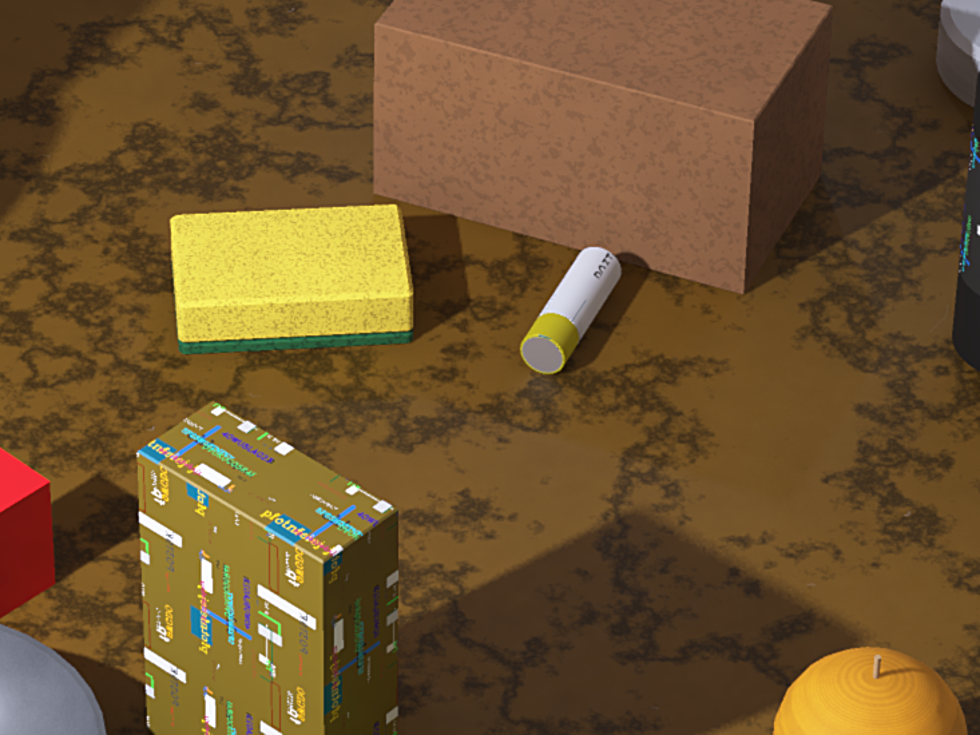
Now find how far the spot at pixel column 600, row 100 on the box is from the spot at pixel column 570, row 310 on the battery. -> 0.09 m
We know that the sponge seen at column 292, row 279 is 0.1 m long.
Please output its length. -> 0.1 m
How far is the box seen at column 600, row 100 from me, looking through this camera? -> 2 m
